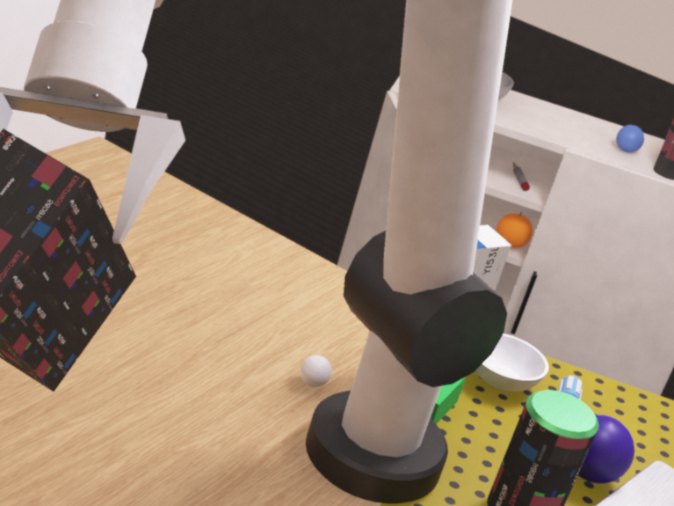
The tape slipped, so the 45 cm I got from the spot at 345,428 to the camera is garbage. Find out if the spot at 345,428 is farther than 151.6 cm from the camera Nope
